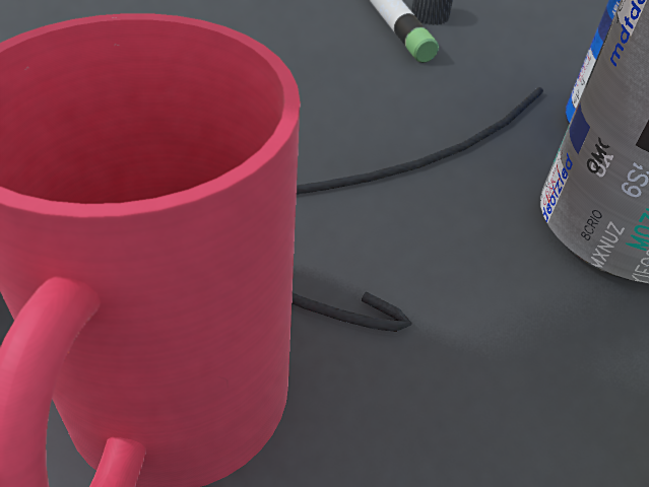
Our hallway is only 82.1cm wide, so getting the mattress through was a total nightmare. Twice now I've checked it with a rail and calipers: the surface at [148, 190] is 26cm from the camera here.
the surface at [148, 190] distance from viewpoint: 26cm
